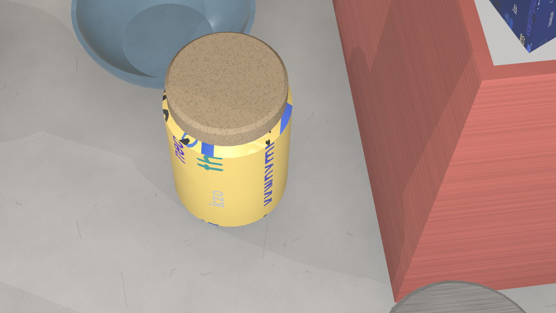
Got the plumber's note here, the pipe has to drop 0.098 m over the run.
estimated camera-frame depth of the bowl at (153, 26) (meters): 0.59
